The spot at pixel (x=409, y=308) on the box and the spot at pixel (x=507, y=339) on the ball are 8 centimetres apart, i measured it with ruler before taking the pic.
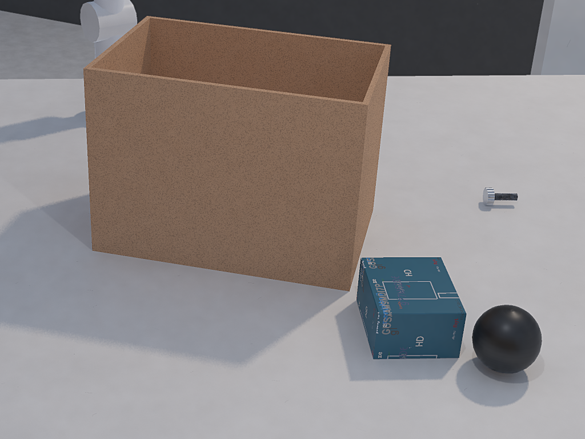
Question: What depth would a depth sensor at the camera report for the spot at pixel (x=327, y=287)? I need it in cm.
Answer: 88.1 centimetres

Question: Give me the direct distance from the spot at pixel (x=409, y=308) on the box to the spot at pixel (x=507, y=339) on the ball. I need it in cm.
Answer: 8 centimetres

